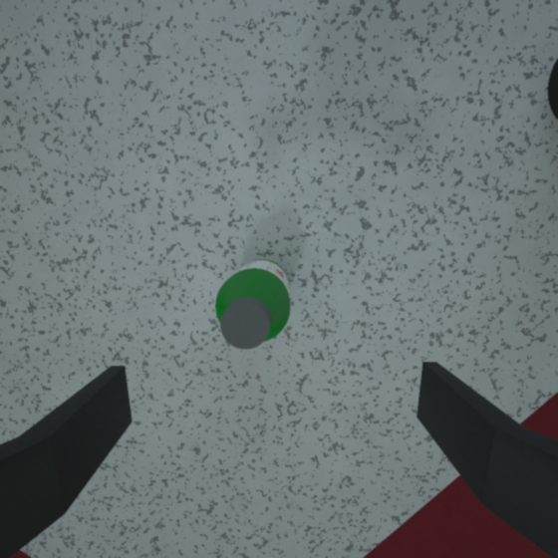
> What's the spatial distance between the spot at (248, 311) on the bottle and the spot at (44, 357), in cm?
Approximately 30.7 centimeters.
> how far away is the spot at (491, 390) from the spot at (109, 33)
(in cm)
Approximately 54.9 centimeters.
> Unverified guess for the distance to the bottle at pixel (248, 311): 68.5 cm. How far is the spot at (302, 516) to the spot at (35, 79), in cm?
Approximately 57.7 centimeters.
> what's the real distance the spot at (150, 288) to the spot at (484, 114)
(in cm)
Approximately 38.5 centimeters.
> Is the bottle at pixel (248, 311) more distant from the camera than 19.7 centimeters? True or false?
False.
